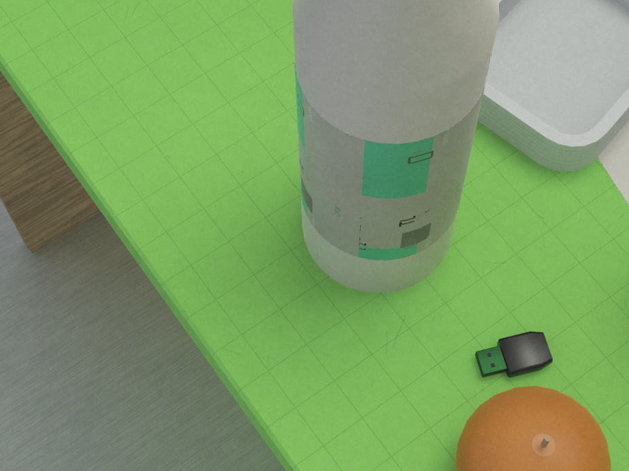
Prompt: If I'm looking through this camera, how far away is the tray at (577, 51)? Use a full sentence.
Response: The camera is separated from the tray at (577, 51) by 65.7 cm.

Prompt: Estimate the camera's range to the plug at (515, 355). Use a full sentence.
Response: The depth at the plug at (515, 355) is 57.5 cm.

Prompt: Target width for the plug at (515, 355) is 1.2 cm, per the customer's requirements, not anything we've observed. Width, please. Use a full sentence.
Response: The true width of the plug at (515, 355) is 1.9 cm.

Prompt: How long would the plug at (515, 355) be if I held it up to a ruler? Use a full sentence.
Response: The span of the plug at (515, 355) along its longest direction is 3.4 cm.

